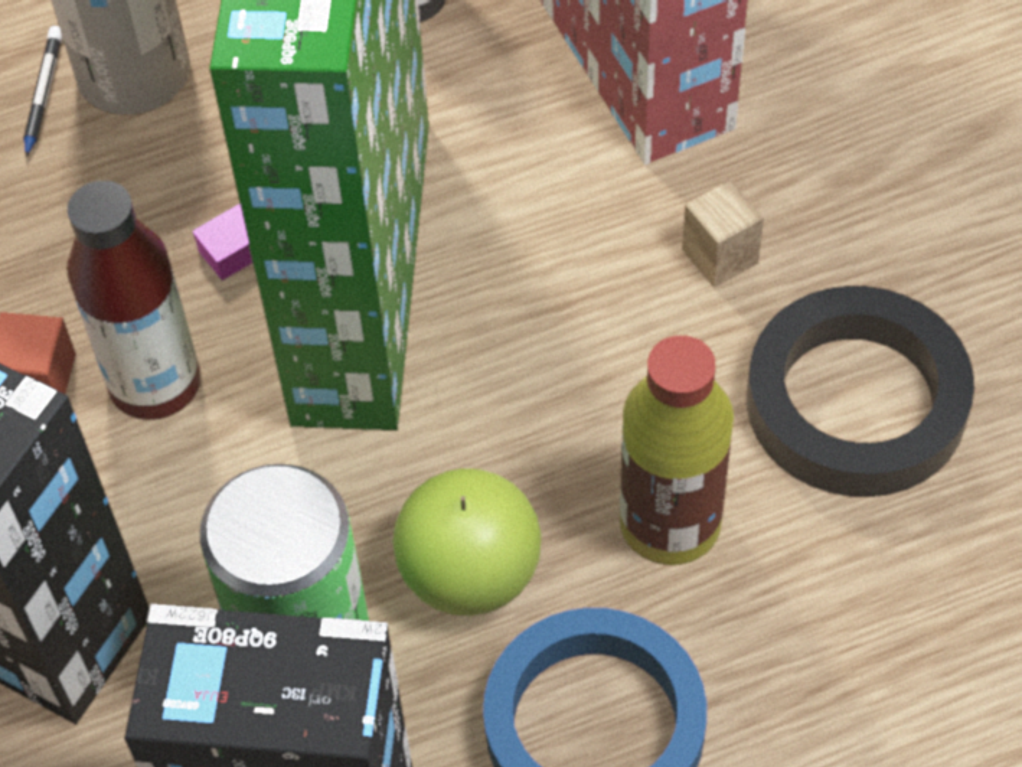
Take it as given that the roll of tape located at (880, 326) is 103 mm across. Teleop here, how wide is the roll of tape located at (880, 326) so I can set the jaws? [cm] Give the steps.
Real size ~ 10.3 cm, as given
No estimate is needed, so the answer is 10.3 cm.
